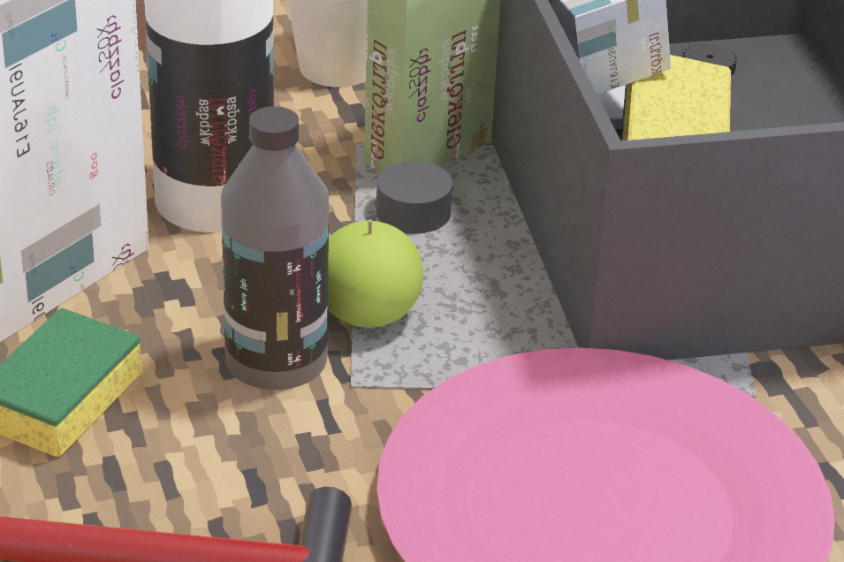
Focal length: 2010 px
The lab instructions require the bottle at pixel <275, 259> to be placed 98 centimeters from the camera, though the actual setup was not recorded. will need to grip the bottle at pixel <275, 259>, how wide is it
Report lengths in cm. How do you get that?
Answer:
Depth ≈ 125.2 cm
Edge pixels: (222, 247), (328, 247)
Span in the image = 328 − 222 = 106 px
Actual span = depth × span in the image / focal length = 125.2 × 106 / 2010 = 6.6 cm
